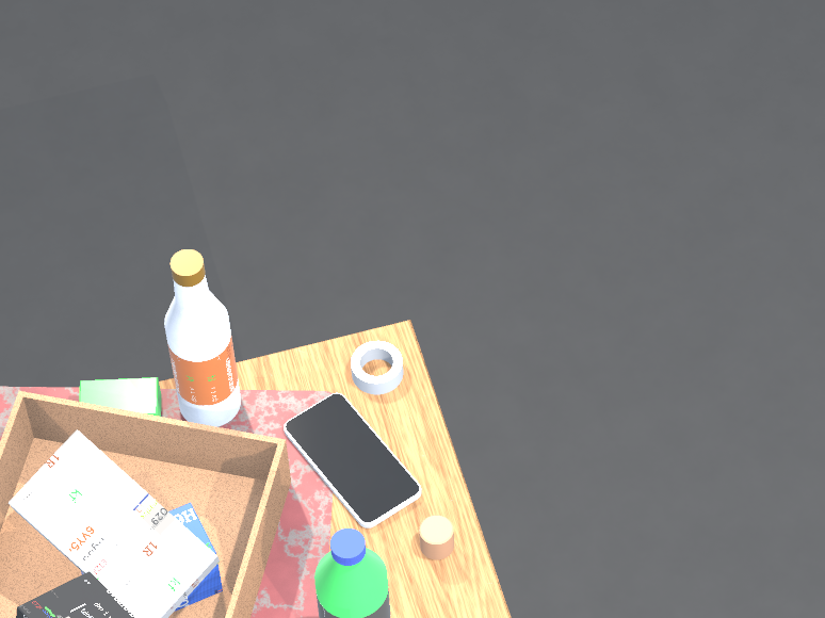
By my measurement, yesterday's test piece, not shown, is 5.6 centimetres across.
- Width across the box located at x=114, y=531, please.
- 9 centimetres.
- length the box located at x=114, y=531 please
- 18 centimetres.
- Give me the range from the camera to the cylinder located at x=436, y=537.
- 266 centimetres.
